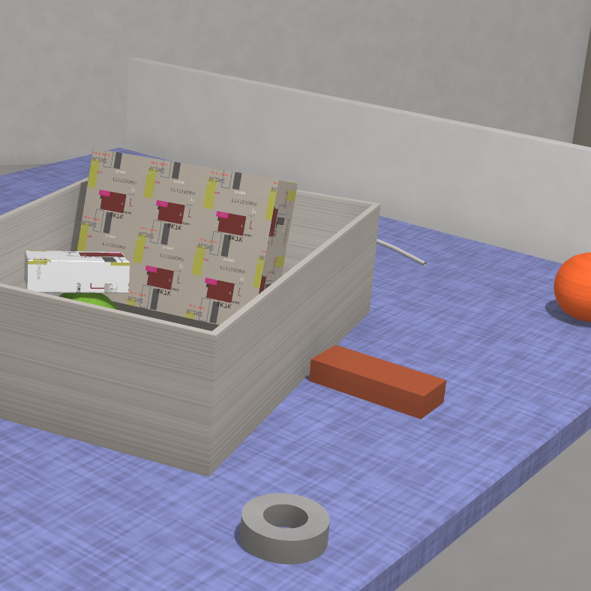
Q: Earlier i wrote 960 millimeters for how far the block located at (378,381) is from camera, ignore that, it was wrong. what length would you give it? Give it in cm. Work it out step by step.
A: Distance from the camera ≈ 106.2 cm
Endpoints: (310, 360), (443, 402)
Apparent size = √((443 − 310)² + (402 − 360)²) = 139 px
Focal length ≈ 1180 px
Actual size = distance from the camera × apparent size ÷ focal length = 106.2 × 139 ÷ 1180 = 12.5 cm
